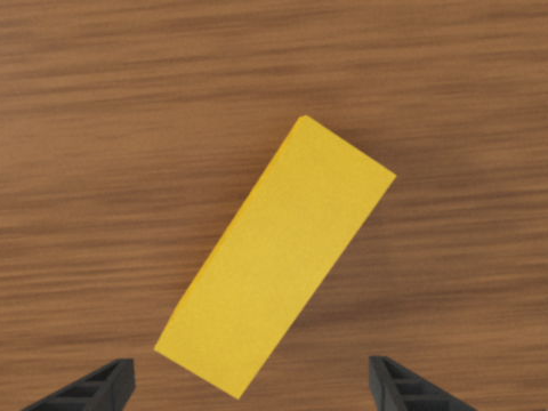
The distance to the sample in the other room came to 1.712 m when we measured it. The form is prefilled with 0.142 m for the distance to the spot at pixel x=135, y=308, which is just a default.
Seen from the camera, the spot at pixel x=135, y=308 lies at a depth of 0.341 m.
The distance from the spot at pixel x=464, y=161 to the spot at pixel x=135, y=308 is 0.268 m.
